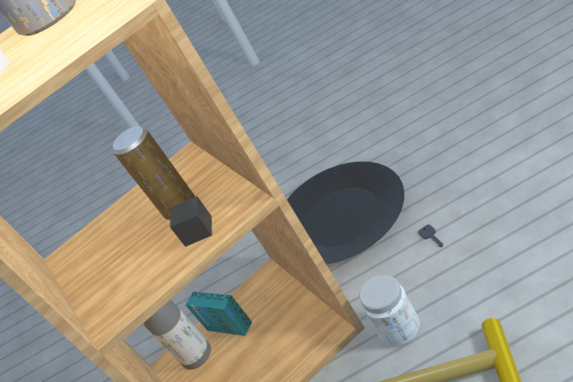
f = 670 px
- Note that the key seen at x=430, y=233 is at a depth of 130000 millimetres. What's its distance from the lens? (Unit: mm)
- It looks closer to 1132 millimetres, so I'd double-check that 130000 millimetres.
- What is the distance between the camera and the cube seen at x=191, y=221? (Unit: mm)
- 852 millimetres
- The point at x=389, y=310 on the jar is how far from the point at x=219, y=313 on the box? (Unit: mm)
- 300 millimetres
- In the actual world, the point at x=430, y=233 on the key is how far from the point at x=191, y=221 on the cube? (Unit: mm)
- 459 millimetres
